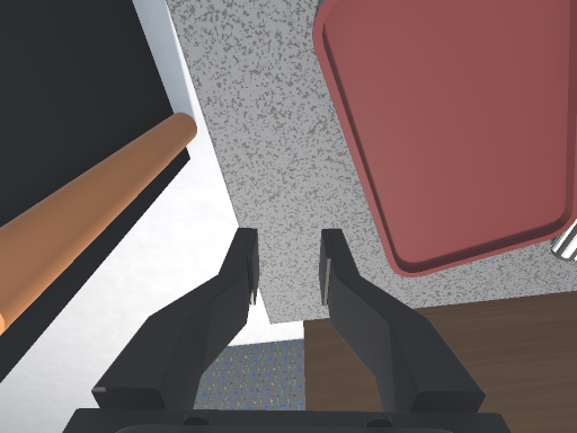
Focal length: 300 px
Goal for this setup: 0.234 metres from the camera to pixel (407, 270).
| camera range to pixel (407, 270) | 0.287 metres |
